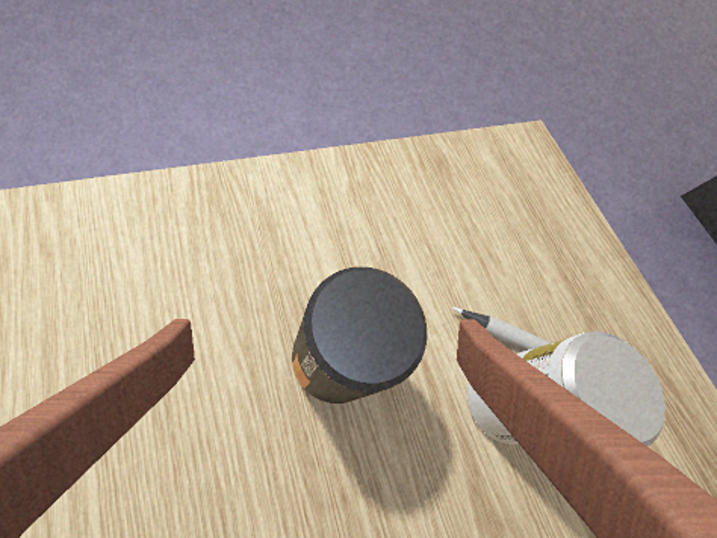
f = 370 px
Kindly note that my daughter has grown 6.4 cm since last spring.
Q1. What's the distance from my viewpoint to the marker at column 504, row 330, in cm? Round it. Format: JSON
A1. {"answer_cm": 34}

